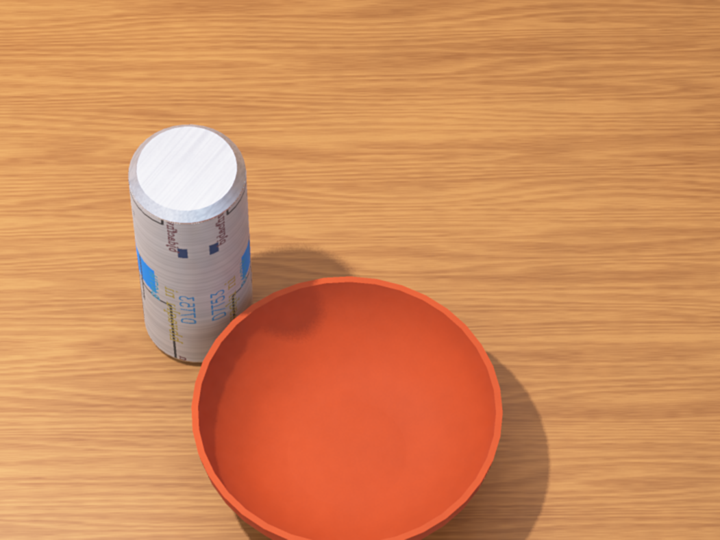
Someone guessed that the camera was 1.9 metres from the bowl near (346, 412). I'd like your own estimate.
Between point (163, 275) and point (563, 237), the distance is 0.2 metres.
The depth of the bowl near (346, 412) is 1.5 metres.
